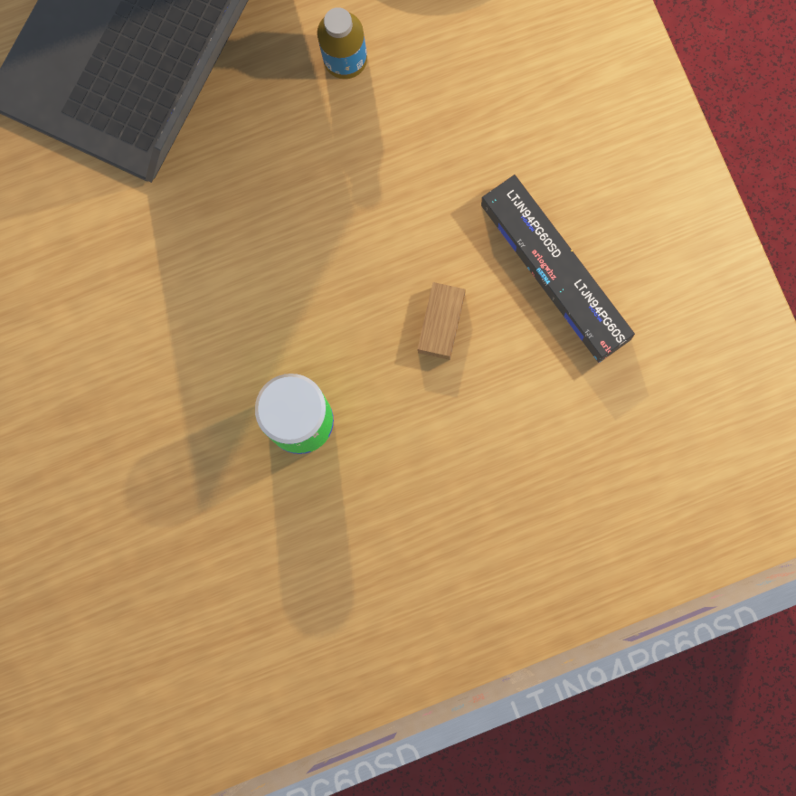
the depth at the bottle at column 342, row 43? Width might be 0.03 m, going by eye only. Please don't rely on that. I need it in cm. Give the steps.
Actual span ~ 5.0 cm
Endpoints: (319, 47), (363, 39)
Span in pixels = sqrt((363 - 319)**2 + (47 - 39)**2) = 45 px
Focal length ~ 1490 px
Depth = focal length * actual span / span in pixels = 1490 * 5.0 / 45 = 165.6 cm
